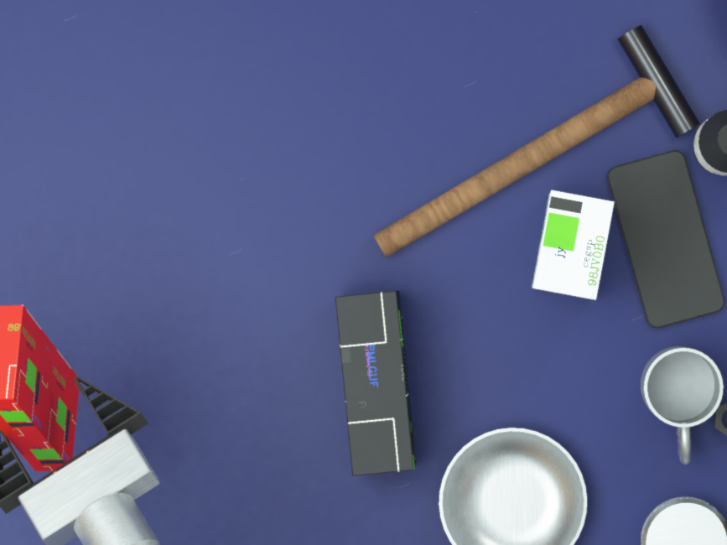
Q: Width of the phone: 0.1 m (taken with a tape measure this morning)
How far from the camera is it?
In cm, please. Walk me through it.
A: True span ≈ 10.0 cm (from the question)
Edges: (627, 249), (704, 228)
Apparent span = √((704 − 627)² + (249 − 228)²) = 80 px
Focal length ≈ 3700 px
Distance = focal length × true span ÷ apparent span = 3700 × 10.0 ÷ 80 = 462.5 cm
